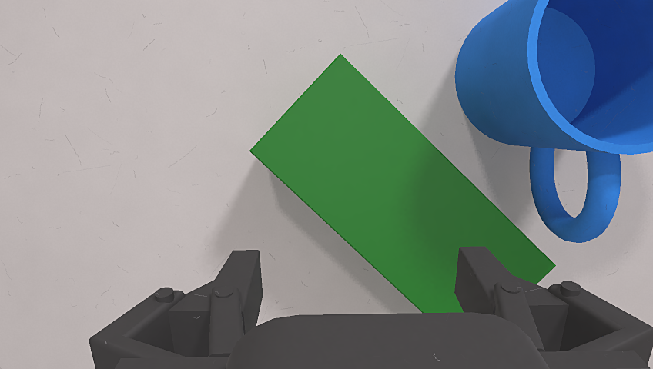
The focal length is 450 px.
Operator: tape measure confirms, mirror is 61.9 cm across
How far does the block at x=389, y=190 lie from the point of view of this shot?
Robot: approx. 18.4 cm
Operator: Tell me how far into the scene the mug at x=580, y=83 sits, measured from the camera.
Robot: approx. 21.2 cm
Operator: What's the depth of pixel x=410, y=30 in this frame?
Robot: approx. 21.3 cm
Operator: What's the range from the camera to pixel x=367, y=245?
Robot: approx. 18.7 cm
